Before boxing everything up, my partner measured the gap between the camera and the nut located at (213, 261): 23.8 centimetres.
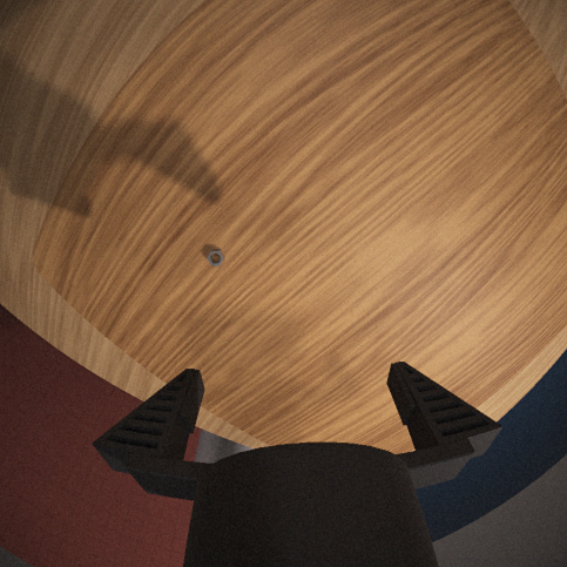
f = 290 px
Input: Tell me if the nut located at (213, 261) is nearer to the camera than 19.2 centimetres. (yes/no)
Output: no
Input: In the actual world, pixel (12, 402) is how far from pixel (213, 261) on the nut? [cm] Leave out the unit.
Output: 74.8
